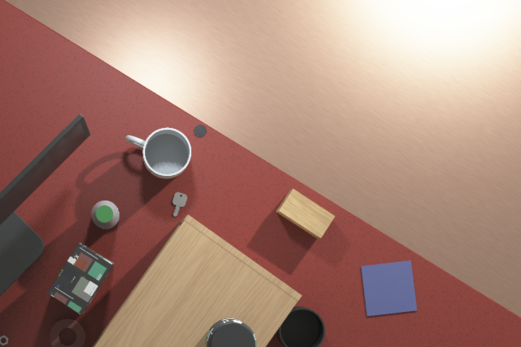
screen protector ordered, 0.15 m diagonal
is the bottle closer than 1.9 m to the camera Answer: no
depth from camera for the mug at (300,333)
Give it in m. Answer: 3
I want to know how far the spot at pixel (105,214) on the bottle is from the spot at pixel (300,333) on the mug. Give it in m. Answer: 0.4
